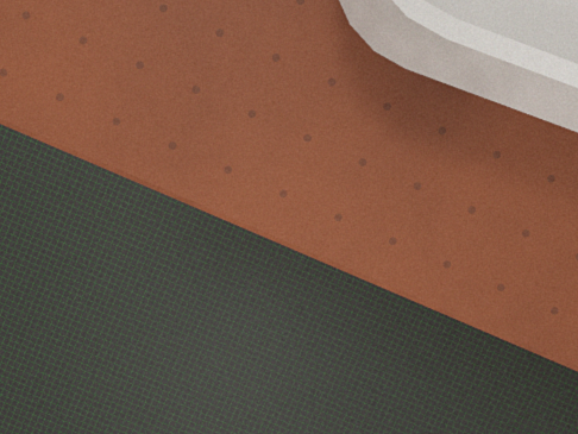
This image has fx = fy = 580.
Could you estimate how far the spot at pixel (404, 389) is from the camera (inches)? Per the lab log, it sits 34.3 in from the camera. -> 34.3 in.
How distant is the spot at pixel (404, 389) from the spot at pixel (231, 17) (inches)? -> 30 in.
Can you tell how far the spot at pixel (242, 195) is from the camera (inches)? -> 8.6 in.
